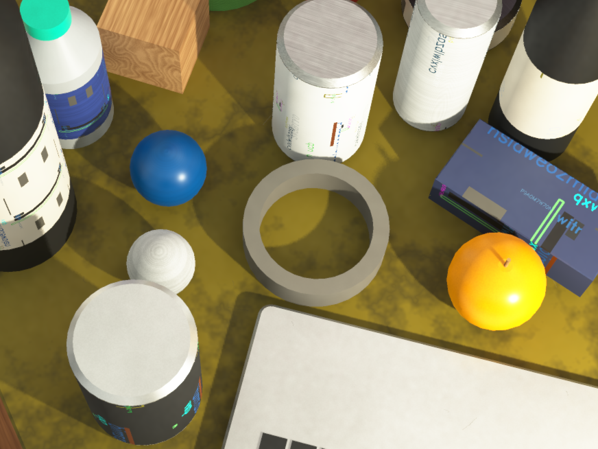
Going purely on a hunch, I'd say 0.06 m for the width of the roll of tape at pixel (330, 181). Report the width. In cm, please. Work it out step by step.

Depth ~ 79.4 cm
Opposite edges: (243, 233), (389, 233)
Size in the image = 389 - 243 = 146 px
Focal length ~ 1200 px
Actual size = depth * size in the image / focal length = 79.4 * 146 / 1200 = 9.7 cm
